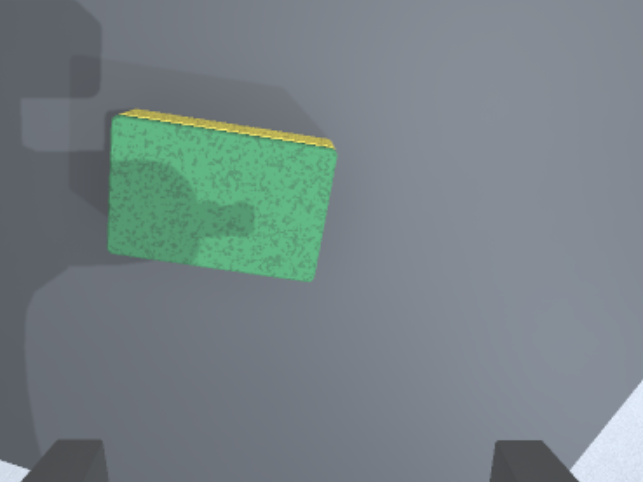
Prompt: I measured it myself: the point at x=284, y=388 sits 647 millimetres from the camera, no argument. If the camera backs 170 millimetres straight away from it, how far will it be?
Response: Going by the figure you gave, it's 817 millimetres.

